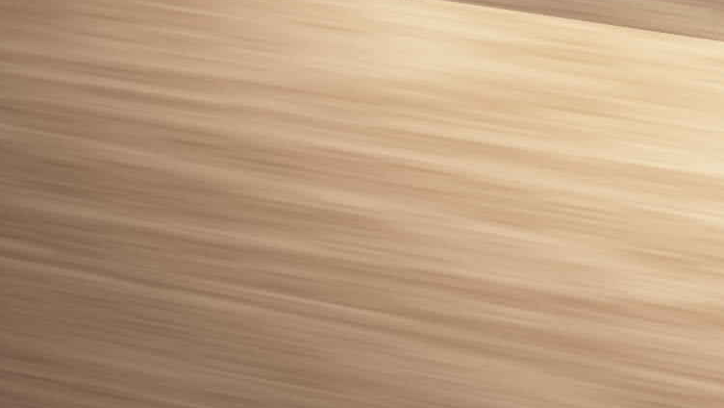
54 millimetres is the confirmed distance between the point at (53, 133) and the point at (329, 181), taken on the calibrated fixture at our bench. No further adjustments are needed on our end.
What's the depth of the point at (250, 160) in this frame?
495 millimetres.
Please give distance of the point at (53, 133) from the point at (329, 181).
54 millimetres.
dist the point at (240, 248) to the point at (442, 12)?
74 millimetres.
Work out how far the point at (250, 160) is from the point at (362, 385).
52 millimetres.
